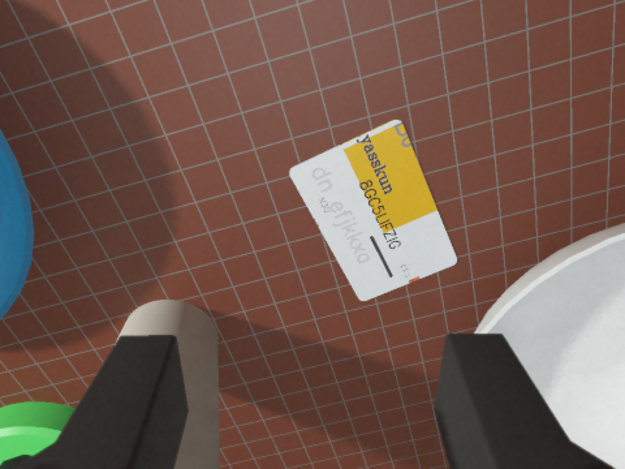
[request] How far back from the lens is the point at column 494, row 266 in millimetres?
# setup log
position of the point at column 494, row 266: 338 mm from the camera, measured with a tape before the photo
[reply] 338
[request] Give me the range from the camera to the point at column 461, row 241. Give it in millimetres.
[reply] 326
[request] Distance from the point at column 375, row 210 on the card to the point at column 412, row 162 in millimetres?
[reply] 35
